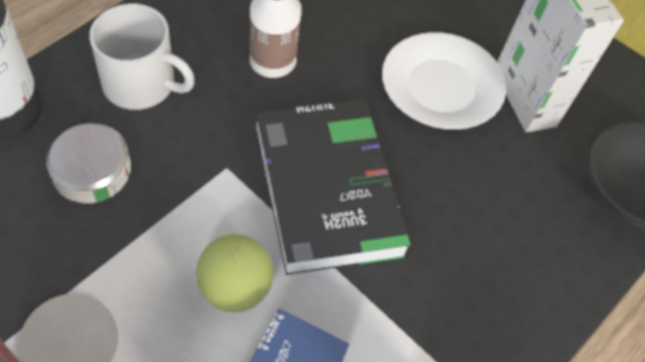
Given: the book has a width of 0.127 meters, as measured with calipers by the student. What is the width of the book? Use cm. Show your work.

True size ≈ 12.7 cm, as given
Answer: 12.7 cm
